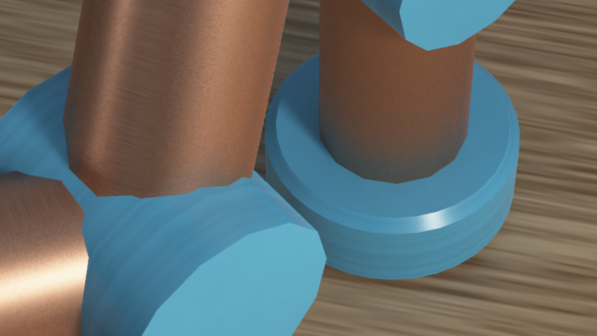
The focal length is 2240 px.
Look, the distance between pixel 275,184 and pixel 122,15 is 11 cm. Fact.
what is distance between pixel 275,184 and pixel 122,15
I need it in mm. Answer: 110 mm
